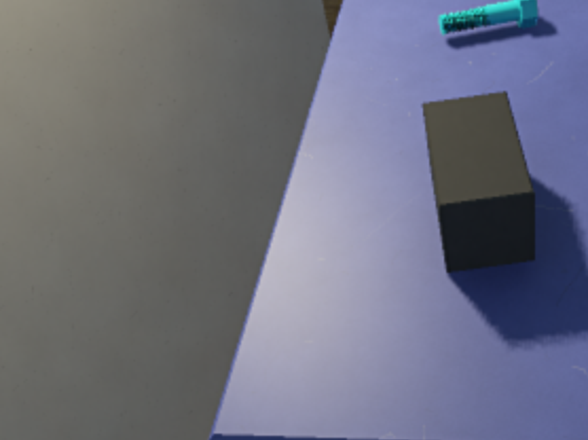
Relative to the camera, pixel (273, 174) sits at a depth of 119.1 cm.
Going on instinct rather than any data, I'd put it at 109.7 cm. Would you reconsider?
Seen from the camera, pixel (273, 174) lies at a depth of 119.1 cm.
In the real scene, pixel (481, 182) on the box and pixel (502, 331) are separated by 5.2 cm, point to point.
